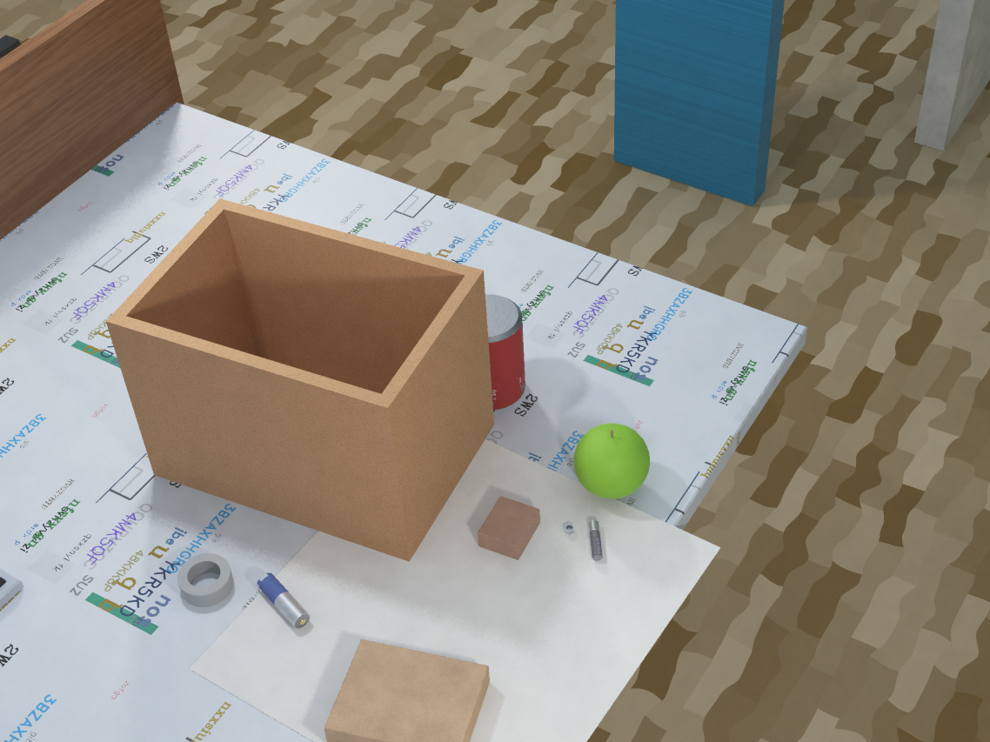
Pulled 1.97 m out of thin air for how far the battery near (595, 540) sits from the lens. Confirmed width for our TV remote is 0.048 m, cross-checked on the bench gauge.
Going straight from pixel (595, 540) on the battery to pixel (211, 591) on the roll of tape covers 0.37 m.
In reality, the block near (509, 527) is 0.05 m wide.
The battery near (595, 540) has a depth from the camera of 1.48 m.
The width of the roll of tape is 0.05 m.
